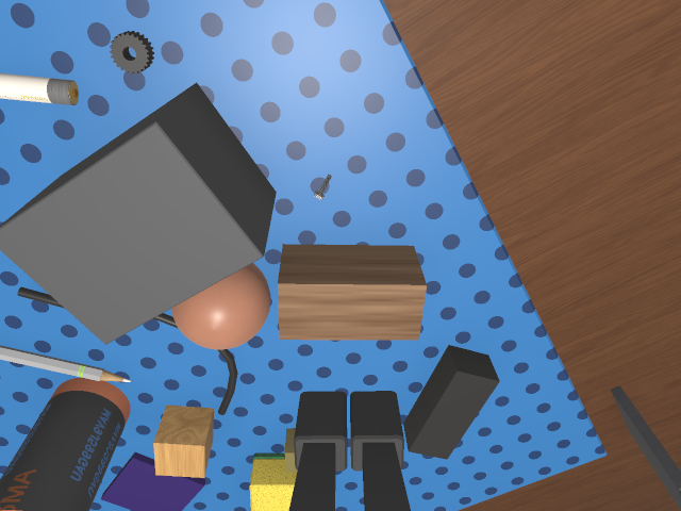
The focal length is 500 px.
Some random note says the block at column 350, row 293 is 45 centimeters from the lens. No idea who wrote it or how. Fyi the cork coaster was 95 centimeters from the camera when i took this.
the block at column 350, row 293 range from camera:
32.1 centimeters
